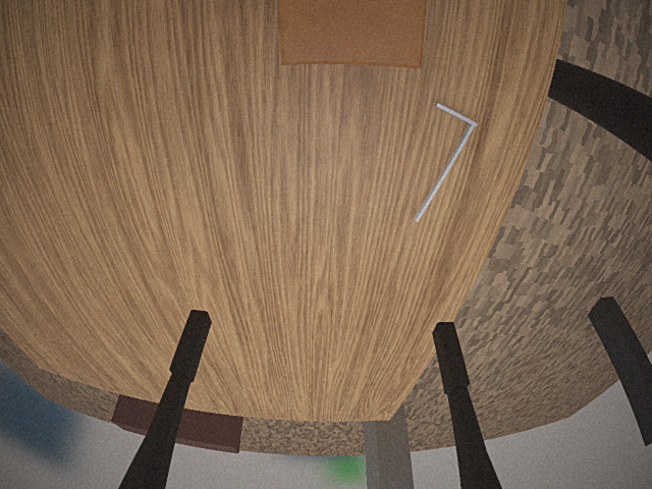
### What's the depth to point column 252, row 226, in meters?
~0.221 m

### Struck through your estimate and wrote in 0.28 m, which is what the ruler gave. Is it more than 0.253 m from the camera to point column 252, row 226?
yes

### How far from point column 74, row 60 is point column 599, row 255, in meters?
~2.469 m

